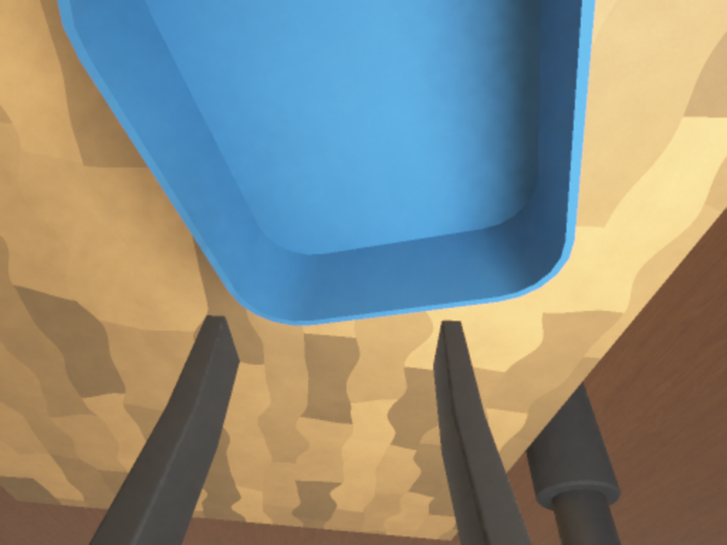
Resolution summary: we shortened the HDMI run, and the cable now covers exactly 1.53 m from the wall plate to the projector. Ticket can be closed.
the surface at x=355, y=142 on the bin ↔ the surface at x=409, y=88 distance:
0.04 m
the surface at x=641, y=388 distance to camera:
1.64 m
